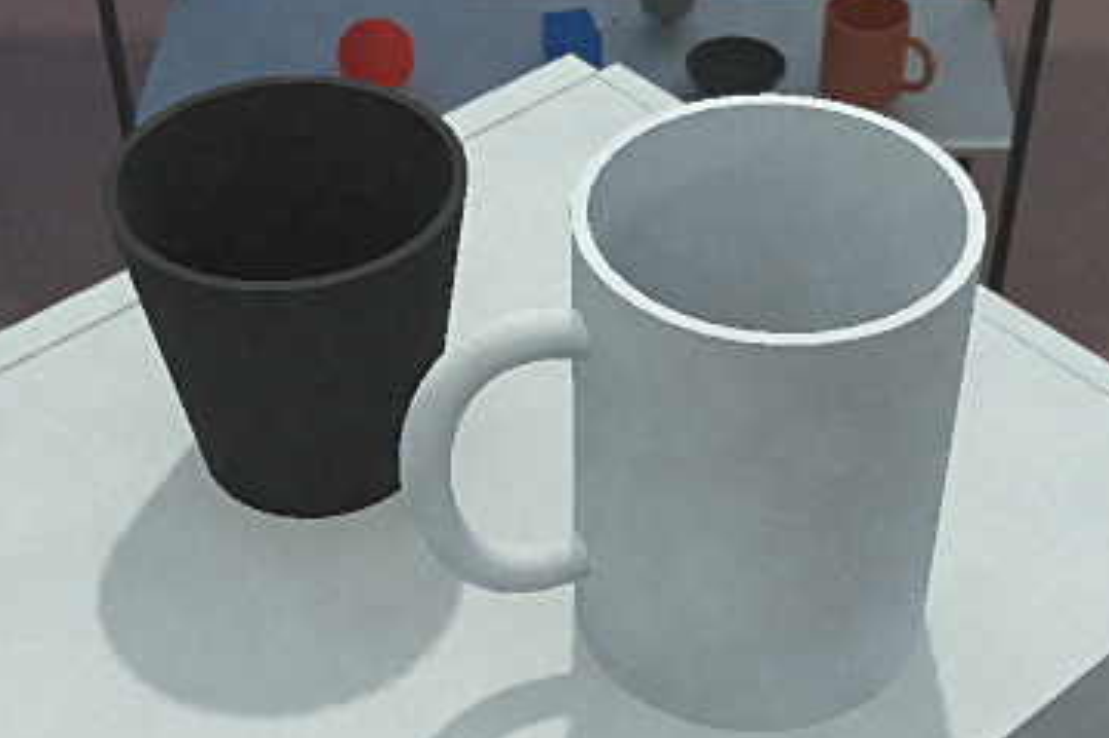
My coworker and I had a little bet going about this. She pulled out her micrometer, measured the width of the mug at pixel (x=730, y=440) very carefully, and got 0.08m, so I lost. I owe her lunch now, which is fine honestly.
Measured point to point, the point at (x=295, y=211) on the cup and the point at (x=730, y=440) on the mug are 0.13m apart.
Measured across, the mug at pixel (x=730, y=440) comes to 0.08m.
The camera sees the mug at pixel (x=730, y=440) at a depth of 0.31m.
